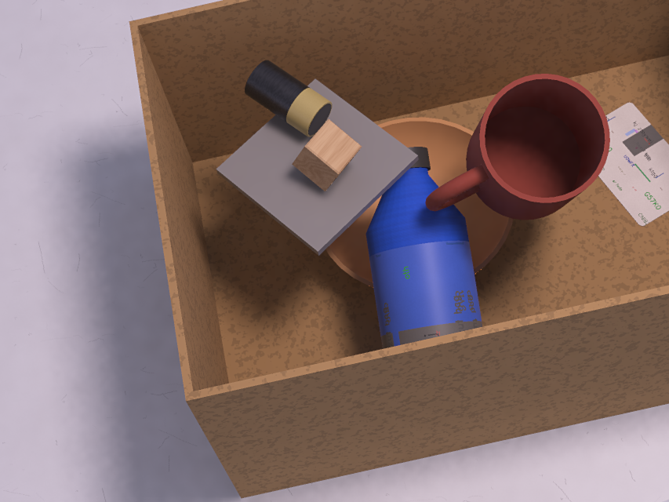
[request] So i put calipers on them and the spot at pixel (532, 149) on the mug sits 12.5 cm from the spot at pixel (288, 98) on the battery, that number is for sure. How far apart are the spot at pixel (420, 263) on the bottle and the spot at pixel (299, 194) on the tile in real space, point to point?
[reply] 6.8 cm.
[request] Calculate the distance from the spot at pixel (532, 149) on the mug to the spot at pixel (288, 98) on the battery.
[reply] 12.5 cm.
